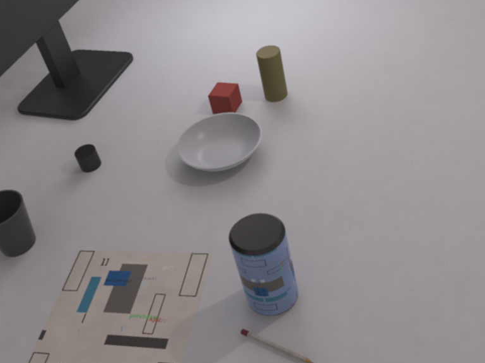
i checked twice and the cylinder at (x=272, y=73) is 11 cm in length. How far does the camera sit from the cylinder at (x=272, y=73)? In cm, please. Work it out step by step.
Real span: about 11.0 cm (your figure)
Endpoints: (267, 45), (276, 100)
Span in the image = sqrt((276 - 267)^2 + (100 - 45)^2) = 56 px
Focal length: about 670 px
Depth = focal length * real span / span in the image = 670 * 11.0 / 56 = 131.6 cm
